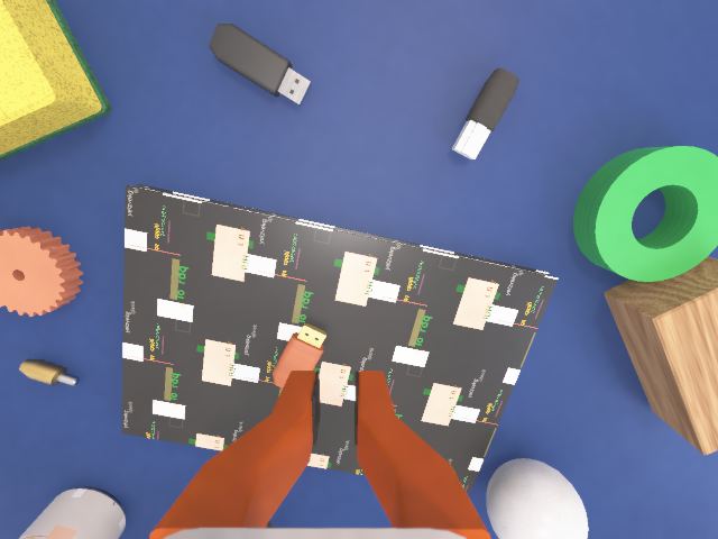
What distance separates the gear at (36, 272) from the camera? around 19 cm
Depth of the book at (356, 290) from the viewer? around 19 cm
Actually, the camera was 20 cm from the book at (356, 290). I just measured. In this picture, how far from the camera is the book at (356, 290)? 20 cm
